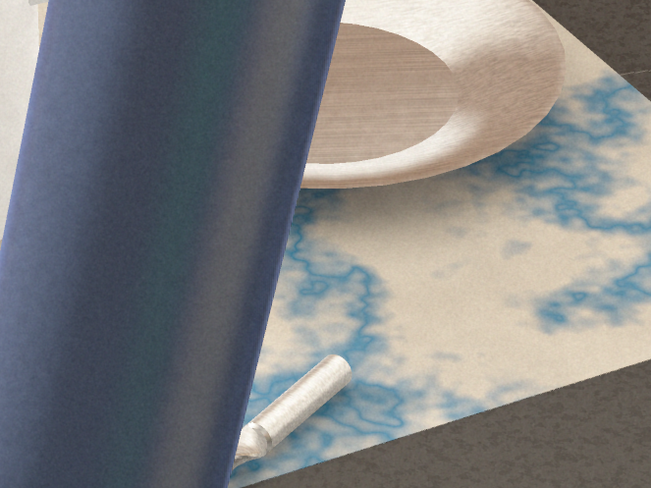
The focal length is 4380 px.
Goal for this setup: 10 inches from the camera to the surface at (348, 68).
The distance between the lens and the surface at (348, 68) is 63 inches.
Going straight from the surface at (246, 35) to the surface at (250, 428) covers 28 inches.
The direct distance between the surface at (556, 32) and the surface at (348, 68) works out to 3 inches.
